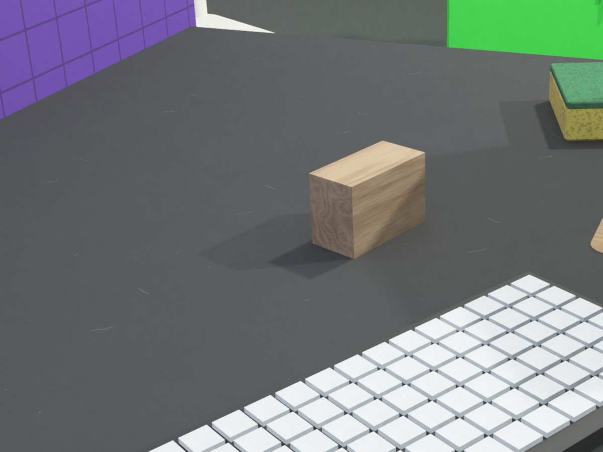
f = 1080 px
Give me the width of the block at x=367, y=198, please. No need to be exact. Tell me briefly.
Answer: Maybe 3 inches.
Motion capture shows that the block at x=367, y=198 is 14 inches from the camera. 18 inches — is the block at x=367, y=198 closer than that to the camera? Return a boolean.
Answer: True
